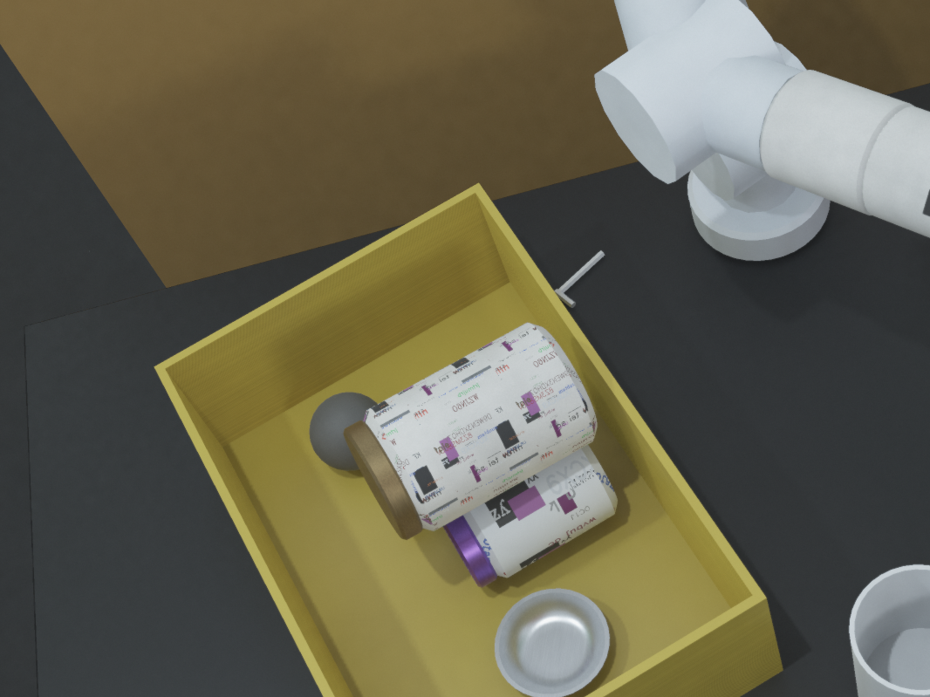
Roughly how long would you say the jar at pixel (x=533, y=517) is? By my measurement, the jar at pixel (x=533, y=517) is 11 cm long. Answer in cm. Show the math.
True span ≈ 11.0 cm (as stated)
No estimate is needed, so the answer is 11.0 cm.
